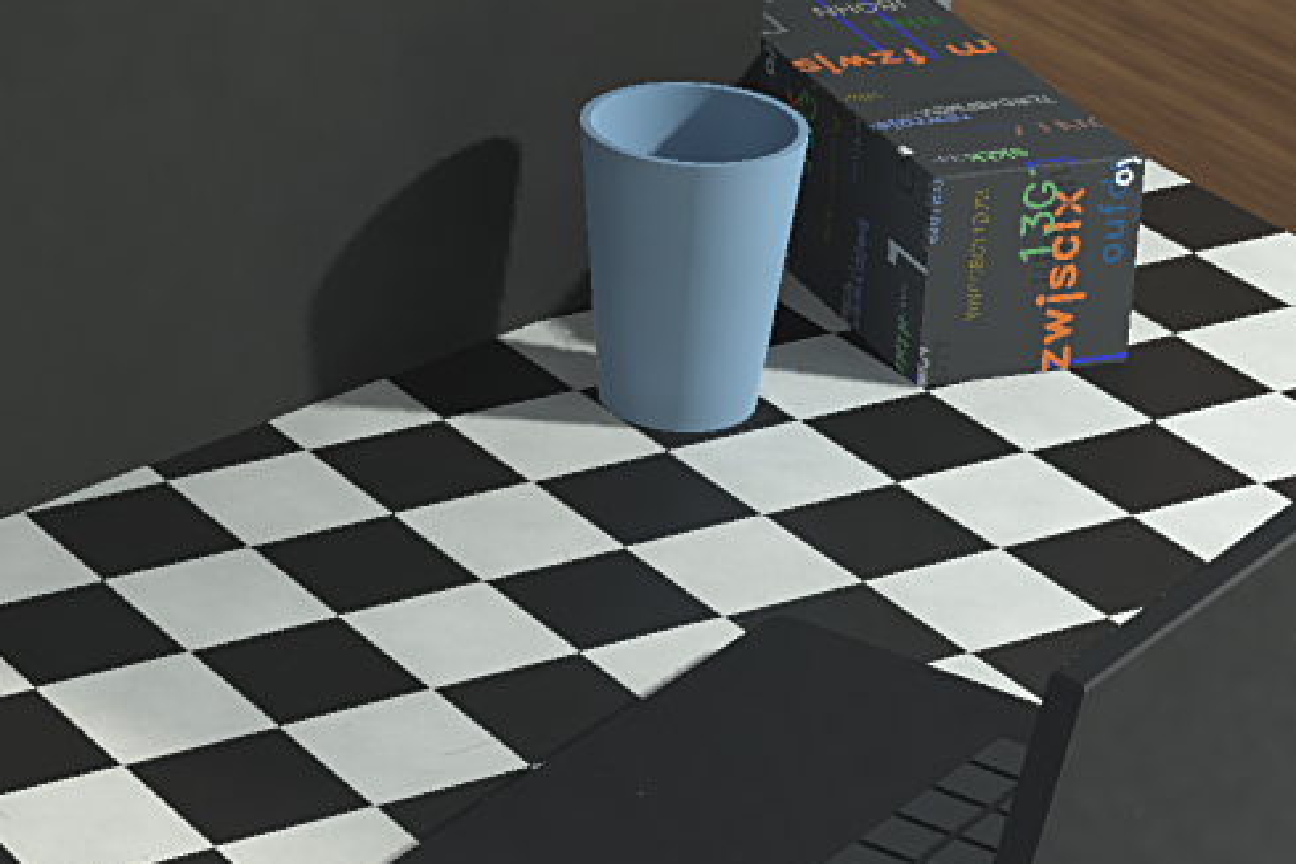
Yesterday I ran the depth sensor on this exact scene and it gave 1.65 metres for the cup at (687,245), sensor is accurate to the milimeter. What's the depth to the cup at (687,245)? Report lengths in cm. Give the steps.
Distance from the camera ≈ 165.0 cm (your figure)
So the depth is 165.0 cm.
